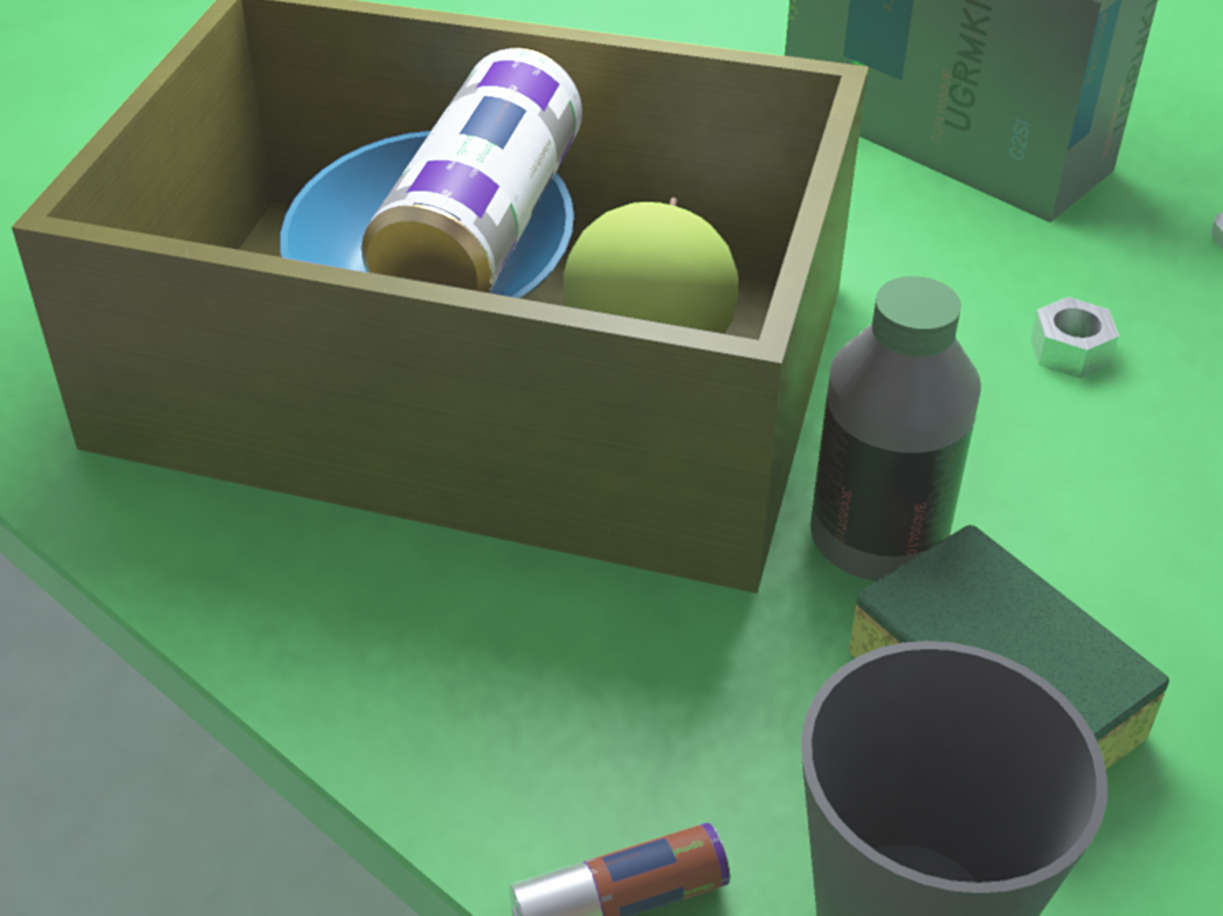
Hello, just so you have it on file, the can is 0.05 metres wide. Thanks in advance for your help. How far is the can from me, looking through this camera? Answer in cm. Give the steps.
Real size ≈ 5.0 cm (from the question)
Edge pixels: (422, 145), (535, 207)
Size in the image = sqrt((535 - 422)^2 + (207 - 145)^2) = 129 px
Focal length ≈ 1630 px
Distance = focal length * real size / size in the image = 1630 * 5.0 / 129 = 63.2 cm
